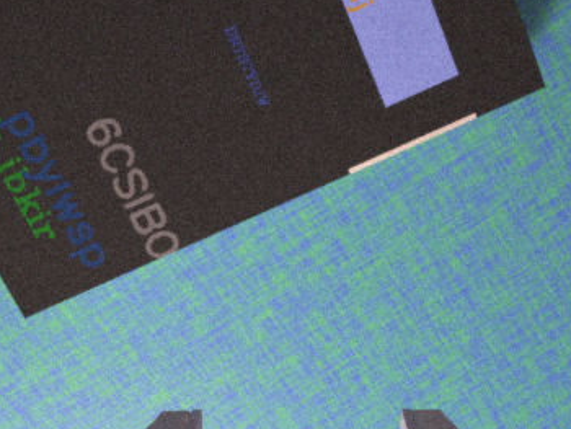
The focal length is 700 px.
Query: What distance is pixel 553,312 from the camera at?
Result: 27.6 centimetres
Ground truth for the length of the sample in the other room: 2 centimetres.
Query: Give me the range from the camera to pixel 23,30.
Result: 22.6 centimetres
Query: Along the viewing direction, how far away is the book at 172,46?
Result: 22.7 centimetres
